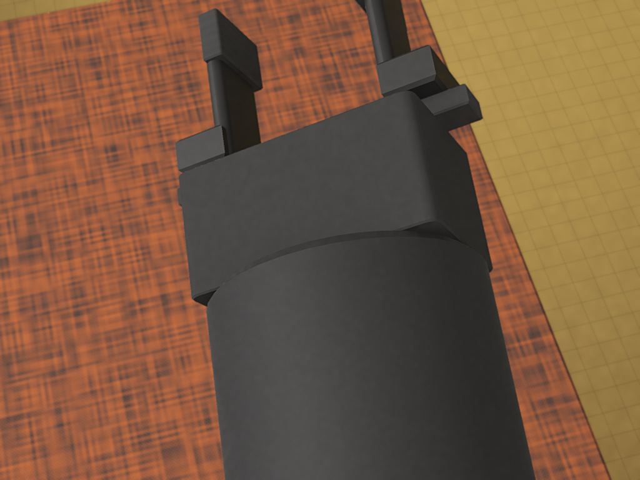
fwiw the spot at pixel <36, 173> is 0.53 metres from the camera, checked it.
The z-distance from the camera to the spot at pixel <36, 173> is 0.53 metres.
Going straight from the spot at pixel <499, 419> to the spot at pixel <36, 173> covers 0.368 metres.
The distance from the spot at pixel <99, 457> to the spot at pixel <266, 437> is 0.27 metres.
